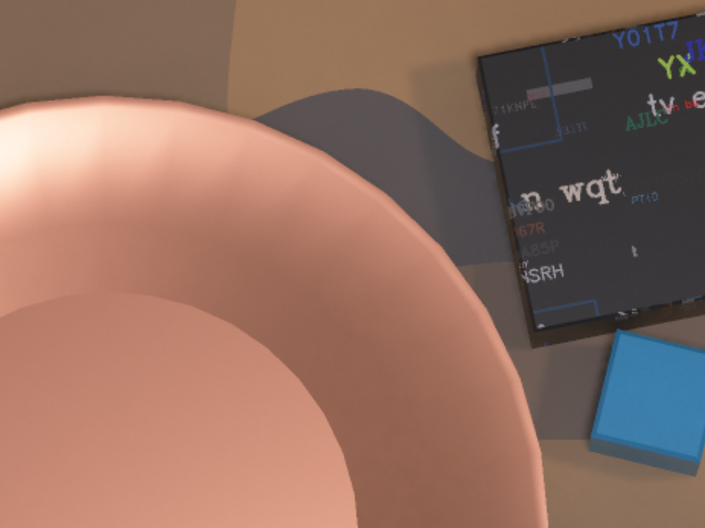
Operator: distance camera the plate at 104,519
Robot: About 1.67 meters from the camera.
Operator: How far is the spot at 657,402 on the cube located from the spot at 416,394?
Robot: 0.06 meters
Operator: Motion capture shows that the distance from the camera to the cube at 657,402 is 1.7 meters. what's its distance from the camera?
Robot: From what you told me, 1.7 meters.
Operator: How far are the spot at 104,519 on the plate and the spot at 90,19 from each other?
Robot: I get 0.13 meters.
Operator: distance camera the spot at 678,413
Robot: The depth is 1.7 meters.
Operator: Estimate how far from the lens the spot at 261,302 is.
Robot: The depth is 1.73 meters.
